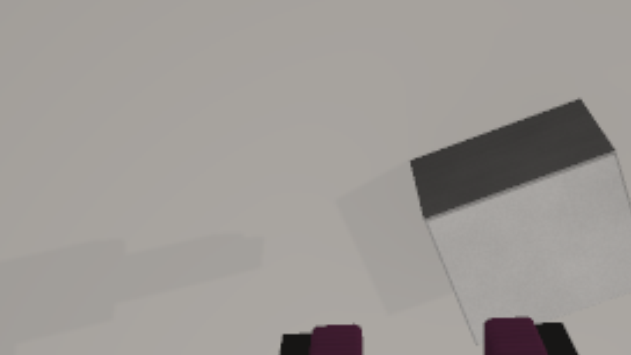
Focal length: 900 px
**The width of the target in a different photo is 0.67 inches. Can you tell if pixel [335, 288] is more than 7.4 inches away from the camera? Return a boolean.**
true

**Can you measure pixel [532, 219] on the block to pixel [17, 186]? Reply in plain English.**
The direct distance between pixel [532, 219] on the block and pixel [17, 186] works out to 5.3 inches.

